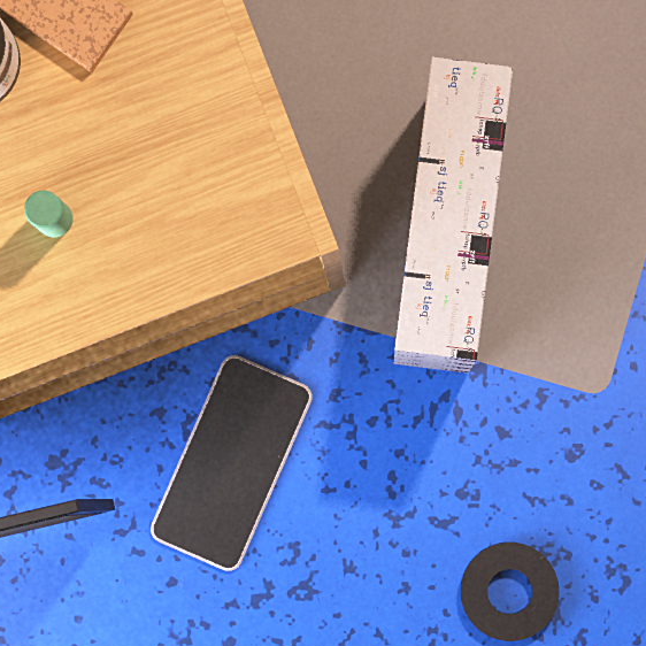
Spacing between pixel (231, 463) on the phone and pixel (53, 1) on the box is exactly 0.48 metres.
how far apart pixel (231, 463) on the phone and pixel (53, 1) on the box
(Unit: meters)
0.48 metres
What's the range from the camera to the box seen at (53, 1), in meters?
2.2 metres
